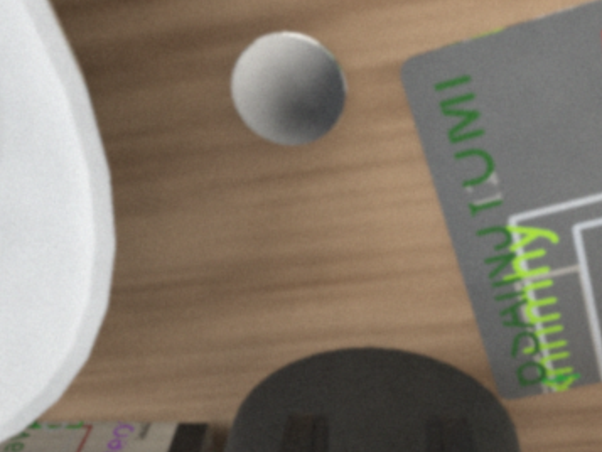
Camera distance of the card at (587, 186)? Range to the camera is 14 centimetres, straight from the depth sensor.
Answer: 14 centimetres
